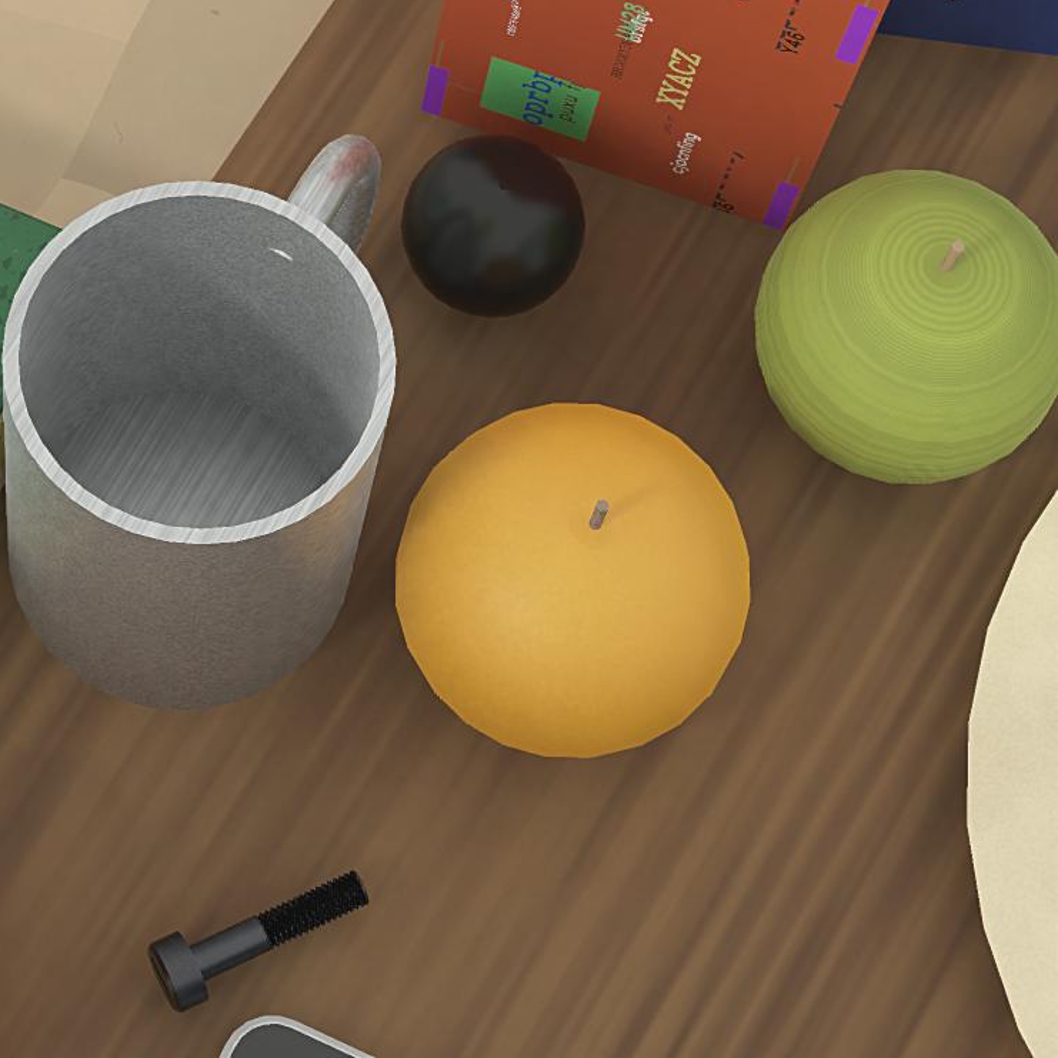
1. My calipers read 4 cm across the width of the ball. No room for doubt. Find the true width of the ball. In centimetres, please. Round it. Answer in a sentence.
That's given as 4 cm.
